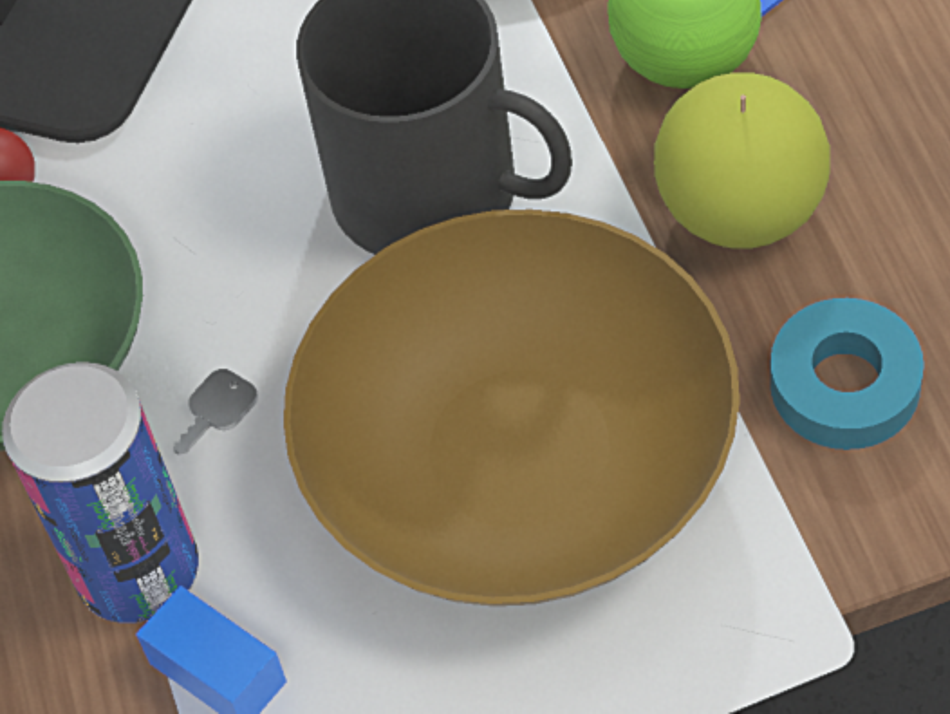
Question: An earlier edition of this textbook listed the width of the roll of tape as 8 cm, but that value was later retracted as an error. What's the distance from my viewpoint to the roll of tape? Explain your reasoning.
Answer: Real size ≈ 6.8 cm
Edge pixels: (770, 374), (922, 374)
Size in the image = 922 − 770 = 152 px
Focal length ≈ 2310 px
Distance from the camera = focal length × real size / size in the image = 2310 × 6.8 / 152 = 103.3 cm
